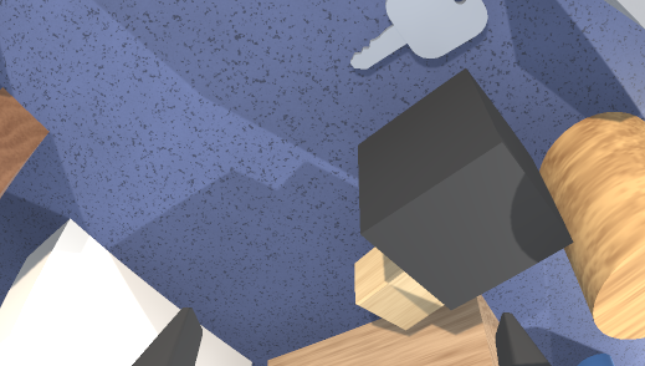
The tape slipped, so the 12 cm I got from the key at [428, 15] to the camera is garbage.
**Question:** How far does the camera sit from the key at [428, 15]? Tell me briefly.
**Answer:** The key at [428, 15] sits about 15 cm away.

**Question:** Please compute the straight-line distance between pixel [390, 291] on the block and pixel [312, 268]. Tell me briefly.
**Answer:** 4 cm or so.

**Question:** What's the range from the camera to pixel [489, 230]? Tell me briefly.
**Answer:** Somewhere near 14 cm.

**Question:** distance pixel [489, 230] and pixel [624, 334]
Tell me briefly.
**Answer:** My estimate is 7 cm.

